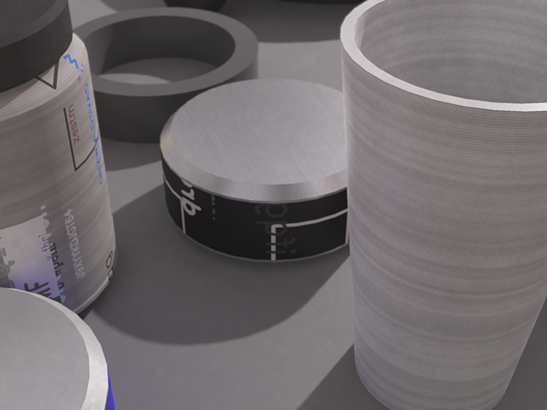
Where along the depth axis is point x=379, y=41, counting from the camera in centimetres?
Estimated at 20.2 cm.
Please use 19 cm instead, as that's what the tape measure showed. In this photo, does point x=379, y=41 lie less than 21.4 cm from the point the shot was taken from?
yes
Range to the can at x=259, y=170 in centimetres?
Depth: 25.2 cm.
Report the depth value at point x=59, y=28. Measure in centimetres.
That's 20.1 cm.
